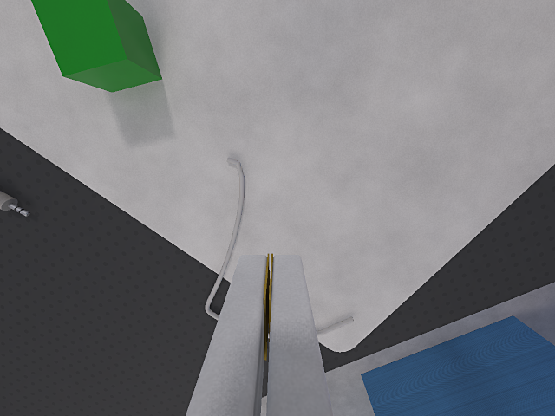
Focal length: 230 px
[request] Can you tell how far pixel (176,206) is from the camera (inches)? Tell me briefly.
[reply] The camera is 6.8 in from pixel (176,206).
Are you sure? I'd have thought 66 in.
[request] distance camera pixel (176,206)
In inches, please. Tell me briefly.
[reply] Around 6.8 in.
